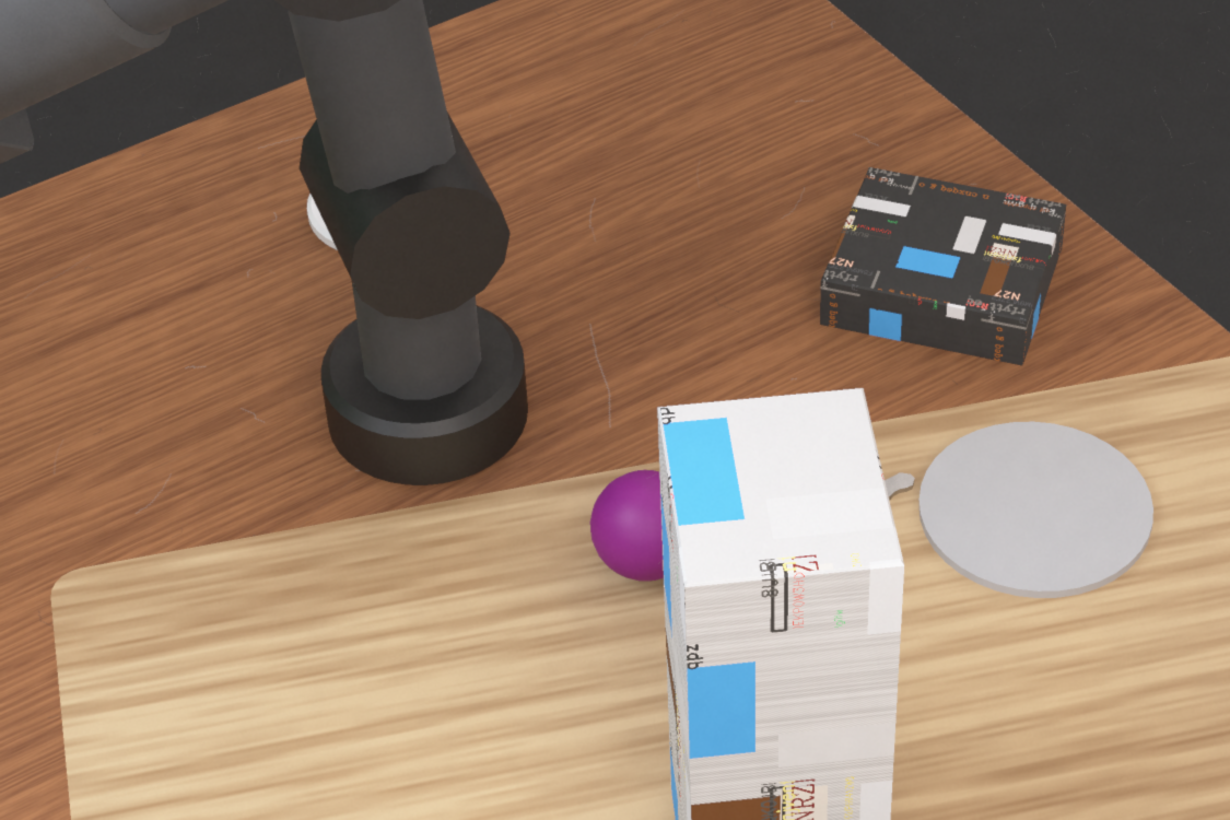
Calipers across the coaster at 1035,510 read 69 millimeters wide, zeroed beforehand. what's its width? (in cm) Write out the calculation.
Physical size ≈ 6.9 cm (as stated)
So the width is 6.9 cm.
